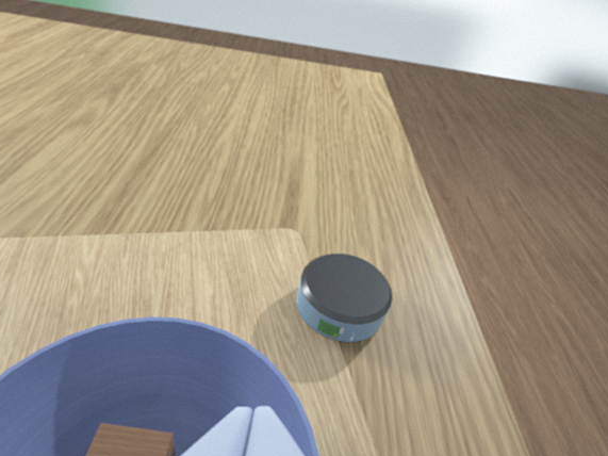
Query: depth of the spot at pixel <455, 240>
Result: It's 1902 mm away.
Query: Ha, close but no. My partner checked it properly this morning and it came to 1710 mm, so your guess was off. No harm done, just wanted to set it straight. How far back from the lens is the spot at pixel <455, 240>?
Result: 1710 mm from the camera.
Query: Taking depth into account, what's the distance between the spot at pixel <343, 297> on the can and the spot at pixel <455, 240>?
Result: I get 1540 mm.
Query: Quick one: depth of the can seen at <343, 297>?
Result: Depth: 303 mm.
